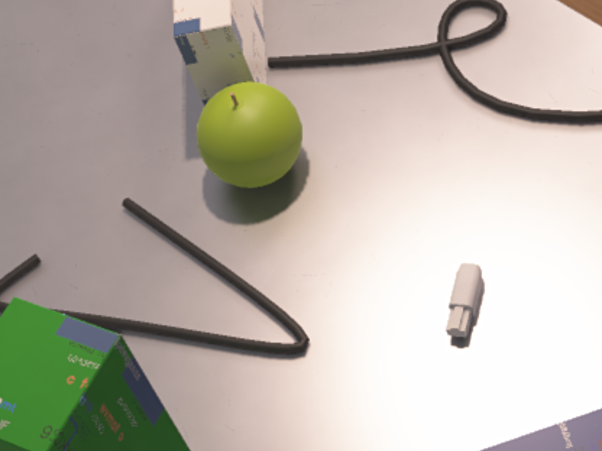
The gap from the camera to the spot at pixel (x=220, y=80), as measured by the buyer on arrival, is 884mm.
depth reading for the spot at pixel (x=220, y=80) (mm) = 884
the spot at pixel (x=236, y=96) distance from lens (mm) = 857
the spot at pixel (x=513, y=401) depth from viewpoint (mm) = 782
